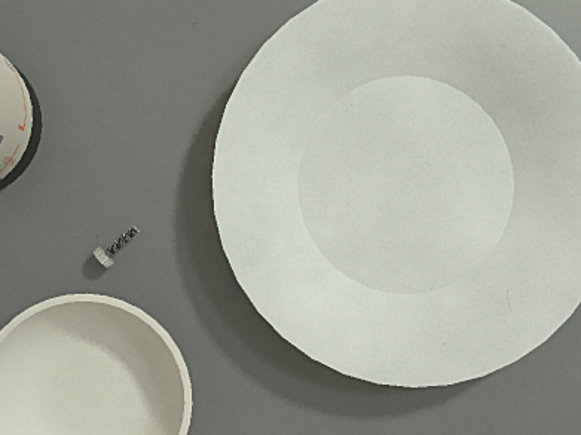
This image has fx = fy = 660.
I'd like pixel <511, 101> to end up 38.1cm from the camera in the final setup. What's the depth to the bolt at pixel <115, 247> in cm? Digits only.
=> 27.8
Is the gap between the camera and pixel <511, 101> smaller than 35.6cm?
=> yes
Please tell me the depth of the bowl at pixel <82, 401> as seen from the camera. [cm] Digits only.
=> 27.6
